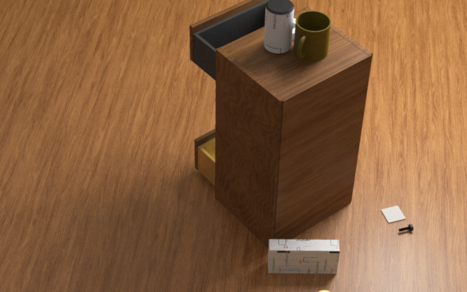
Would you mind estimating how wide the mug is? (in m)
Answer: 0.08 m.
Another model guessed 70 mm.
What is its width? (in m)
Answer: 0.08 m.
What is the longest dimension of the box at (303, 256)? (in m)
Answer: 0.18 m.
